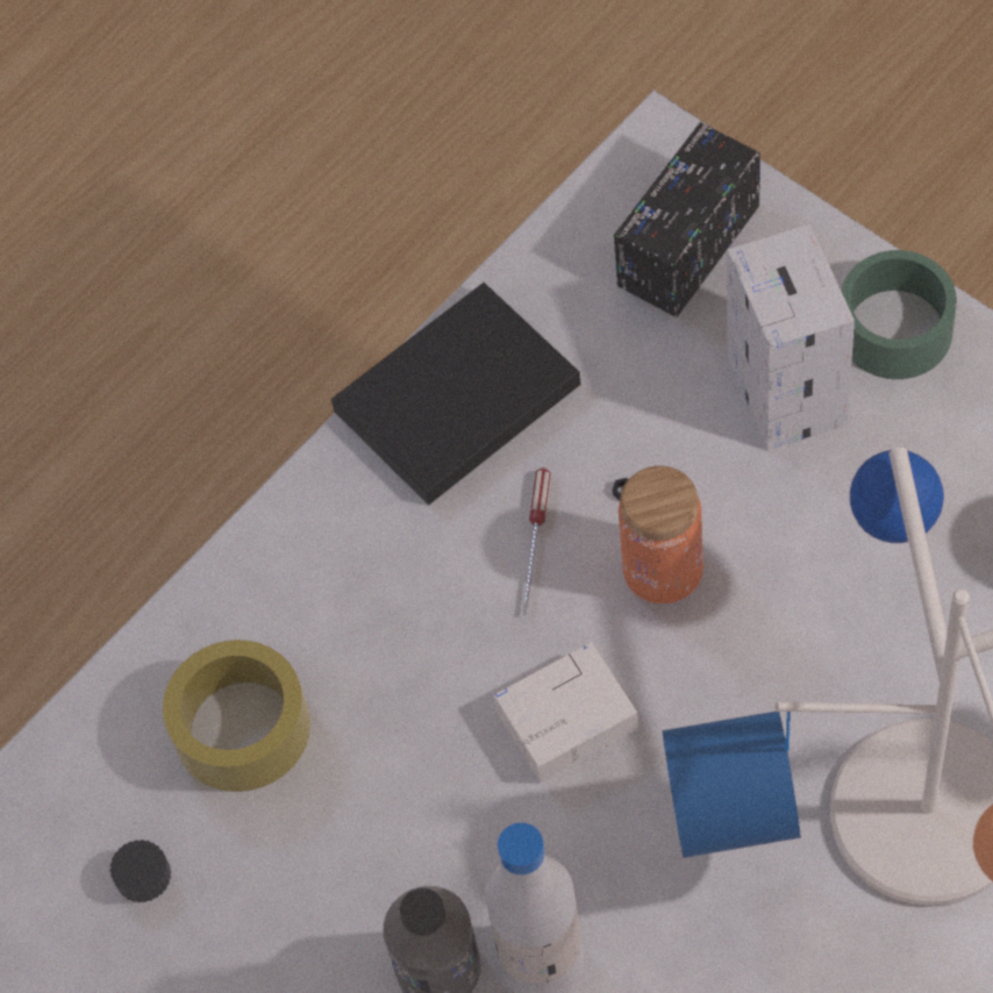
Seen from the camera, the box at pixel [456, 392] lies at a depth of 7.4 feet.
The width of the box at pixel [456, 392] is 0.5 feet.
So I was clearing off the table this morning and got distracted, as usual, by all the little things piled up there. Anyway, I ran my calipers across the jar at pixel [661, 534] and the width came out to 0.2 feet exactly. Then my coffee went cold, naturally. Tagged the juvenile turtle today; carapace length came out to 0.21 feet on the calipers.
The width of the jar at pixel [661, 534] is 0.2 feet.
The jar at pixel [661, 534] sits 6.9 feet from the camera.
